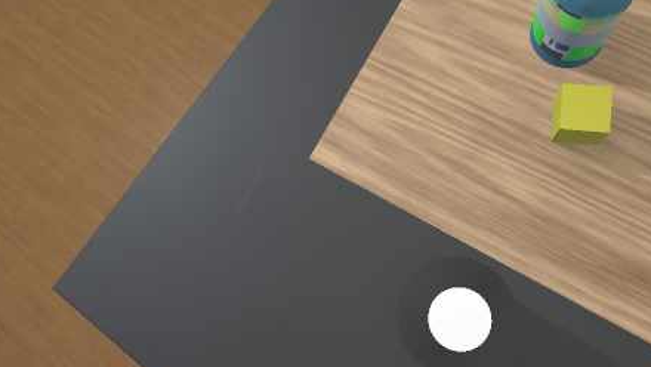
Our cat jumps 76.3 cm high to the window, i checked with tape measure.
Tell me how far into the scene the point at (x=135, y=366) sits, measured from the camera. approx. 126.9 cm
